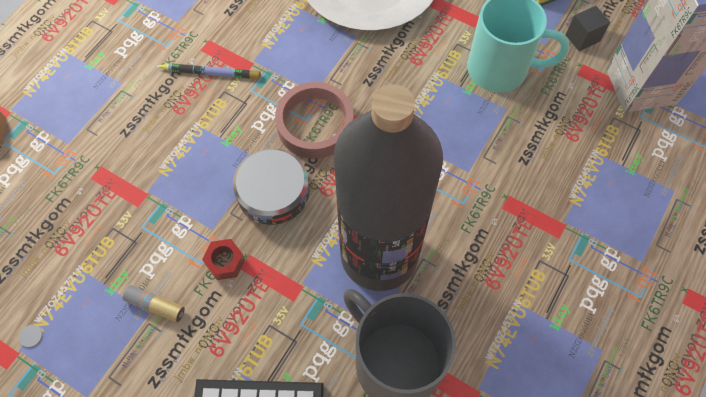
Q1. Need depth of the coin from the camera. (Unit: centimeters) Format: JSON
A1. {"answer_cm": 70.5}

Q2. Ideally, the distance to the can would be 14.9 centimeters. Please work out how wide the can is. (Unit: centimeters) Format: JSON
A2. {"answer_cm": 8.3}

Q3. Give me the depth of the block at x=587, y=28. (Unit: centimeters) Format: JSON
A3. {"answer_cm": 82.4}

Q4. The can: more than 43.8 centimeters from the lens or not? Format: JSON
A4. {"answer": true}

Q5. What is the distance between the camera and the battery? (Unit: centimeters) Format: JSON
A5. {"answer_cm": 70.3}

